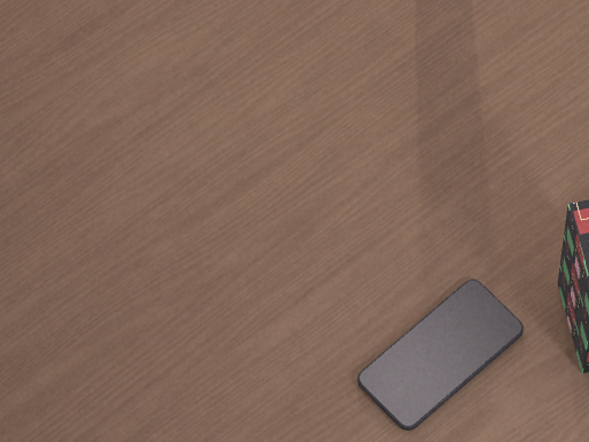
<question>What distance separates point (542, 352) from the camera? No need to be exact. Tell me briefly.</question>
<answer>Point (542, 352) is at a depth of 2.7 m.</answer>
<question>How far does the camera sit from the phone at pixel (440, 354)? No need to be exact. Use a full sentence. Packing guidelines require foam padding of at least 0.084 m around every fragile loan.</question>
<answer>The phone at pixel (440, 354) is at a depth of 2.7 m.</answer>
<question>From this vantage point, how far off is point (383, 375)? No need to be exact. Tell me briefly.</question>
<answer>The camera sees point (383, 375) at a depth of 2.6 m.</answer>
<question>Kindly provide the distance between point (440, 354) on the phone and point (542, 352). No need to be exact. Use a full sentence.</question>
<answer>Going straight from point (440, 354) on the phone to point (542, 352) covers 0.1 m.</answer>
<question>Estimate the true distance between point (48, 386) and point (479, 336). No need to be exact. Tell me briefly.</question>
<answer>As the crow flies, point (48, 386) to point (479, 336) is 0.4 m.</answer>
